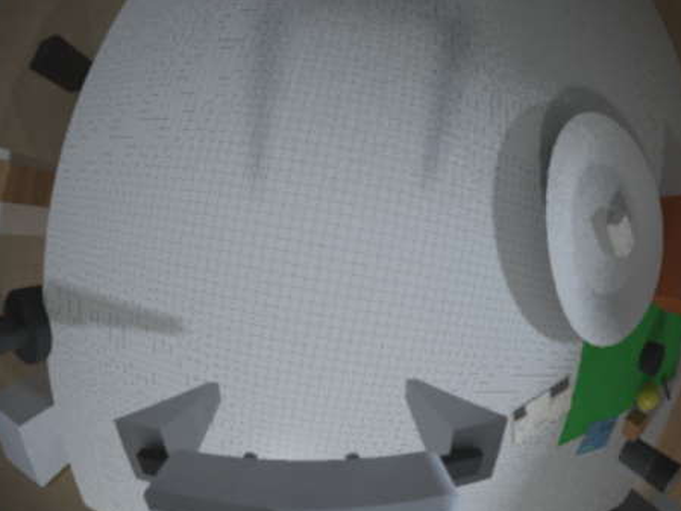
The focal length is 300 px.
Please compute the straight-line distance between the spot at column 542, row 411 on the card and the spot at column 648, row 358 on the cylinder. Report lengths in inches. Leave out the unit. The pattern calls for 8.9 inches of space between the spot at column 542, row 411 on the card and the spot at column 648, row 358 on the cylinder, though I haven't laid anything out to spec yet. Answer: 8.5
